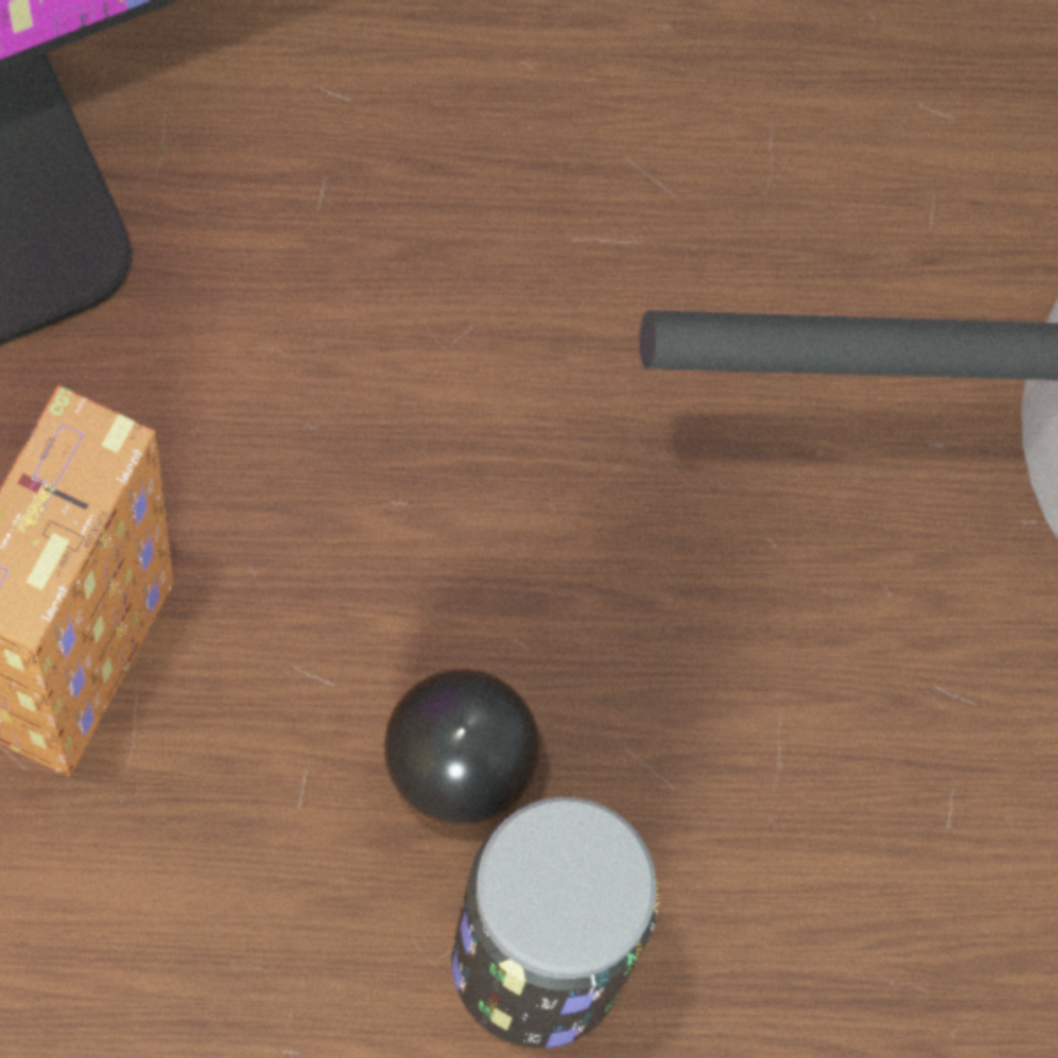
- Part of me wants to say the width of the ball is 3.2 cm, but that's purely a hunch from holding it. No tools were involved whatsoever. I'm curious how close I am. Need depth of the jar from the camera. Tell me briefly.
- That's 112.9 cm.
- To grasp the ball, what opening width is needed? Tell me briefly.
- My estimate is 5.9 cm.
